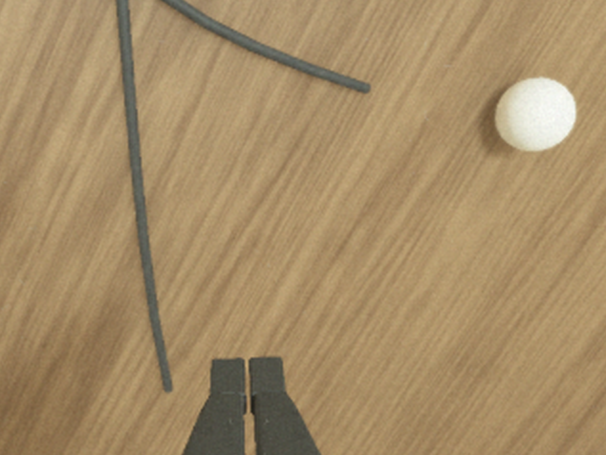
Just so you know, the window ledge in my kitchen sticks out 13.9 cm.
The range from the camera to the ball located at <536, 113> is 34.4 cm.
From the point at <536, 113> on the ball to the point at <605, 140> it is 11.6 cm.
